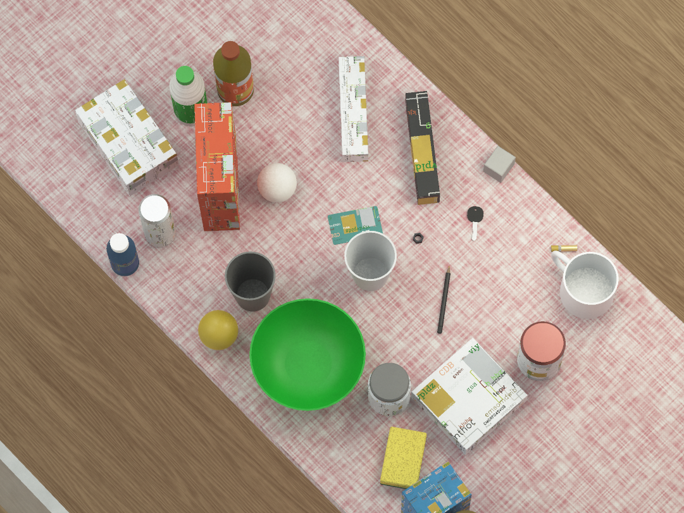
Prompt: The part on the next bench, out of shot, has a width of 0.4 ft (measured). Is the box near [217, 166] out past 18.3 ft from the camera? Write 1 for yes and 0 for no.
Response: 0

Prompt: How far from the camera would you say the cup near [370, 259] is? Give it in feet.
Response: 15.4

